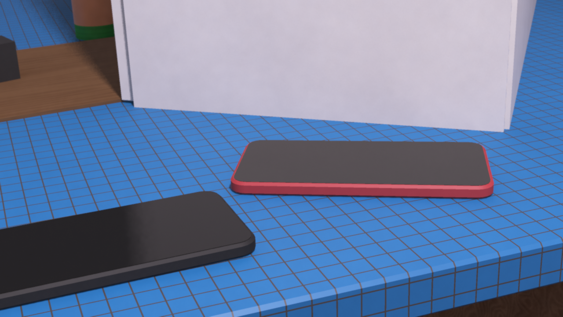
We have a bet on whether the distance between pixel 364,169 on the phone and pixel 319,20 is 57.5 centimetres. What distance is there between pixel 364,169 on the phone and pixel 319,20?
13.8 centimetres.
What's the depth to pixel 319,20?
61.4 centimetres.
